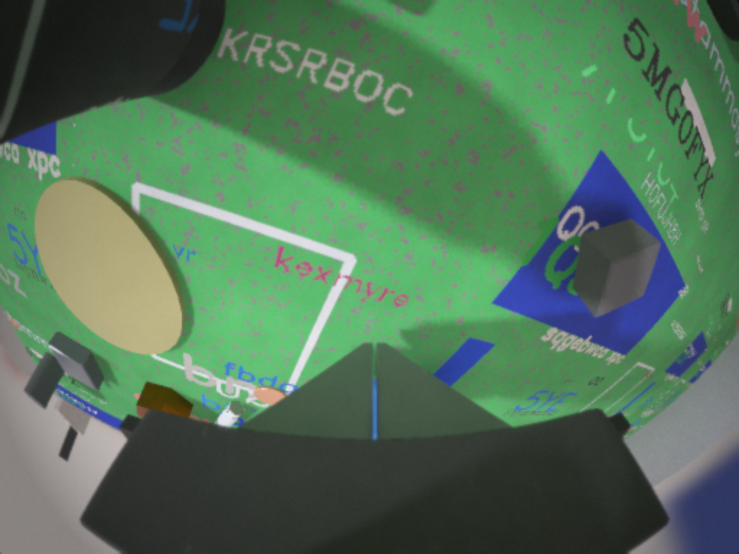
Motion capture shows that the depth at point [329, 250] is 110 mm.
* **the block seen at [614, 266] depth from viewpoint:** 89 mm
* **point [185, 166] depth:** 84 mm
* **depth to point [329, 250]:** 110 mm
